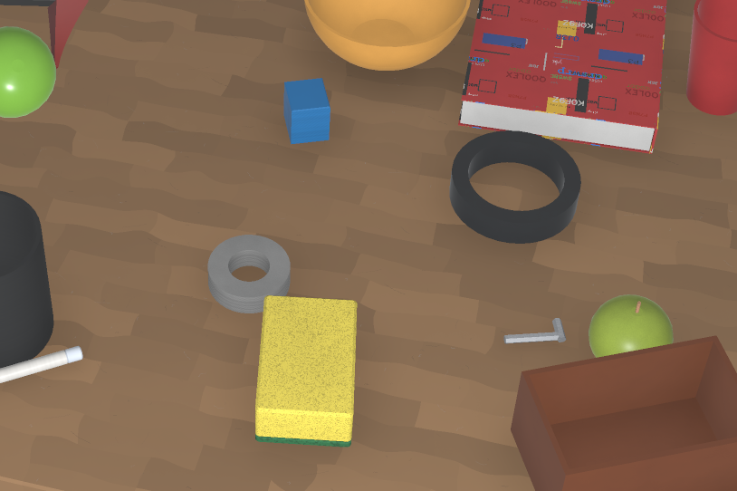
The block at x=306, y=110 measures 0.04 m across.
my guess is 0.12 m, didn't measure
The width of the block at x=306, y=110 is 0.04 m.
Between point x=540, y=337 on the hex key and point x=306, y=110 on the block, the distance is 0.27 m.
